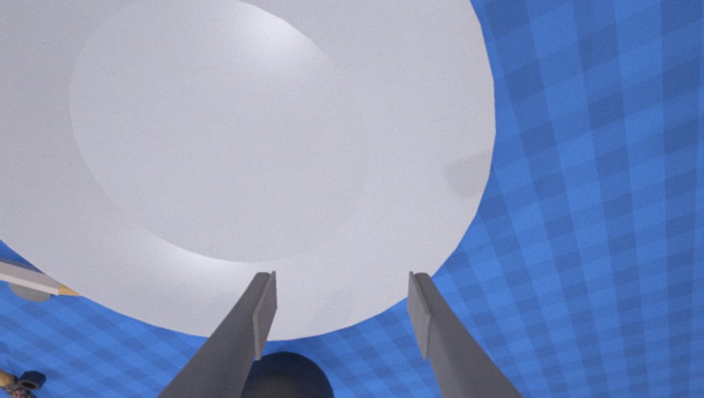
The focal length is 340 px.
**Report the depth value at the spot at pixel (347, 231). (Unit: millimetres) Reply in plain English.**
Roughly 162 millimetres.

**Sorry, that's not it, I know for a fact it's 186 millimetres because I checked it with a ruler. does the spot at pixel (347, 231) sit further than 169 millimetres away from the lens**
yes

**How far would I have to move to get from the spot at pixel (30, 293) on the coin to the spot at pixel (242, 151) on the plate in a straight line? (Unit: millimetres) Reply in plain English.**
It comes to 184 millimetres.

